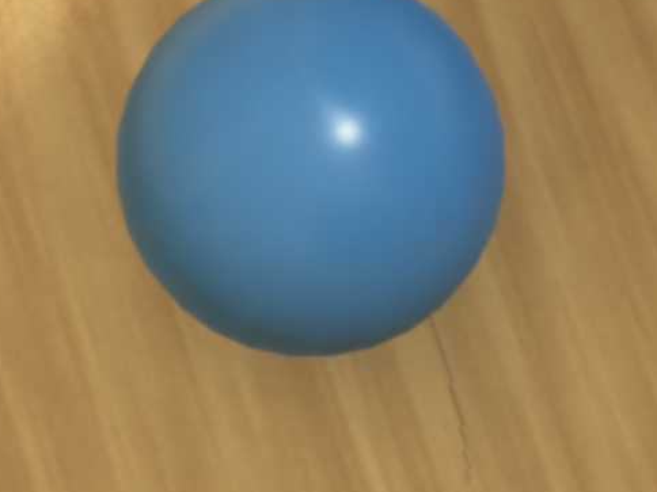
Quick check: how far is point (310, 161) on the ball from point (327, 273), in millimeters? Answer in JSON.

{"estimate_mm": 13}

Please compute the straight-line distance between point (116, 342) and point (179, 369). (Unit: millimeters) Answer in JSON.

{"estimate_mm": 8}

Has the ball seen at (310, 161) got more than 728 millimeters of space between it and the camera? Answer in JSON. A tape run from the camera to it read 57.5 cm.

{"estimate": false}

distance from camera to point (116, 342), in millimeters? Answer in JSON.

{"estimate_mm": 611}

